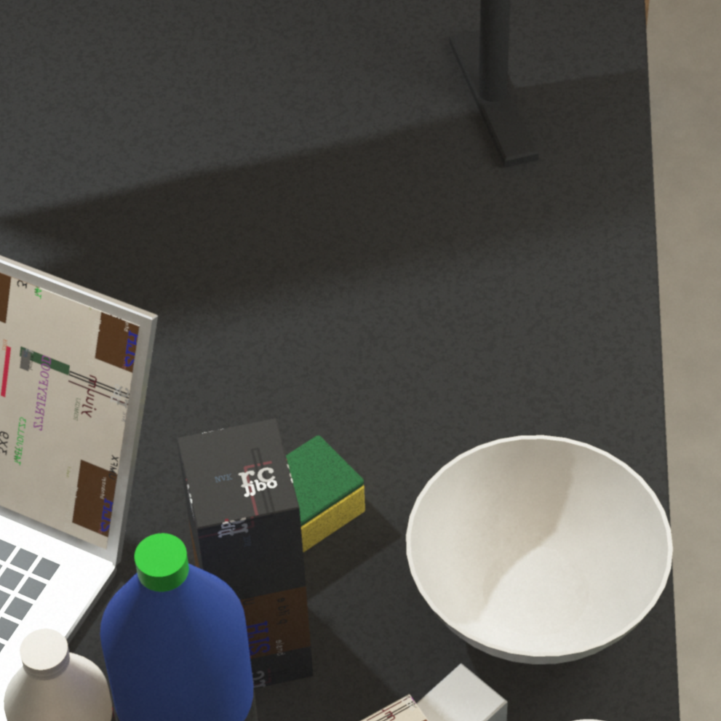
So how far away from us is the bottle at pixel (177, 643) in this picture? 4.3 feet
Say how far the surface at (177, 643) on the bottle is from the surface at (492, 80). 2.5 feet
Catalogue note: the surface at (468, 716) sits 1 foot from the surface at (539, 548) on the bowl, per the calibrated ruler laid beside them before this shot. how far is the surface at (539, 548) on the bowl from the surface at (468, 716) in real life 1 foot
